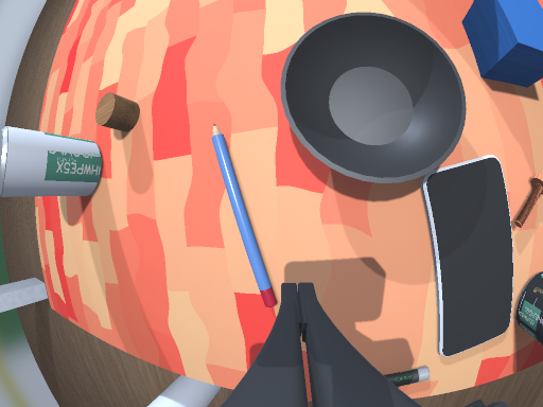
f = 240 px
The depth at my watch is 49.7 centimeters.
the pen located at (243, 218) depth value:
16.8 centimeters
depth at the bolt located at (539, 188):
10.1 centimeters
